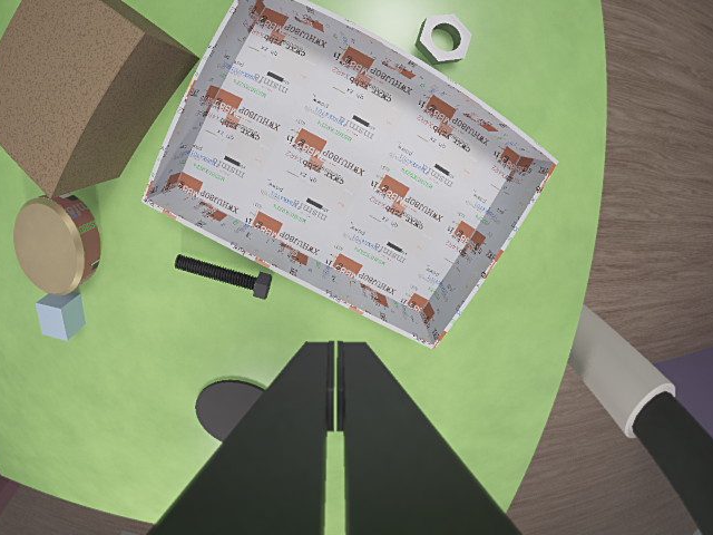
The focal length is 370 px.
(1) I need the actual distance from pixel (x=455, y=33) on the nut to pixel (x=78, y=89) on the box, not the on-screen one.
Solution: Around 24 centimeters.
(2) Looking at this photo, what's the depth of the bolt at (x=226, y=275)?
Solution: Around 26 centimeters.
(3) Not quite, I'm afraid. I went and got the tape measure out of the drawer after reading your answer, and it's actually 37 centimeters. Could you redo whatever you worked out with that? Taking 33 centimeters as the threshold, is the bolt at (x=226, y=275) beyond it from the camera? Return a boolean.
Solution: True
